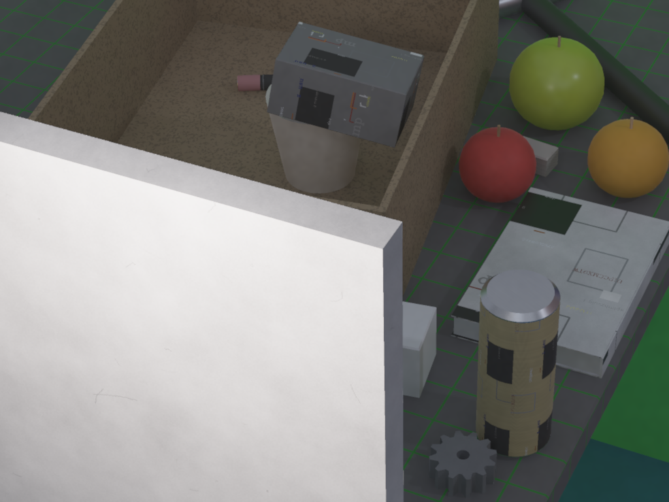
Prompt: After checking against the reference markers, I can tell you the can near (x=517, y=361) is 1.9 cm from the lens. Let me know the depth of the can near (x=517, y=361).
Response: 1.9 cm can't be right. It looks like about 115.2 cm.

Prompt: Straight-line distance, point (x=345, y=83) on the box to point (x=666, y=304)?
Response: 81.4 cm

